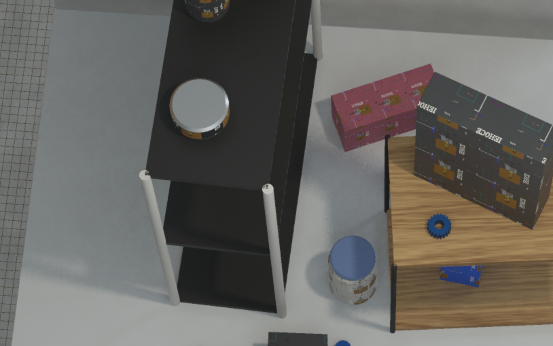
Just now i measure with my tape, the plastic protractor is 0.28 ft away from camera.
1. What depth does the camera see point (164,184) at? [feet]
13.7
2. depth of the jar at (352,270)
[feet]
13
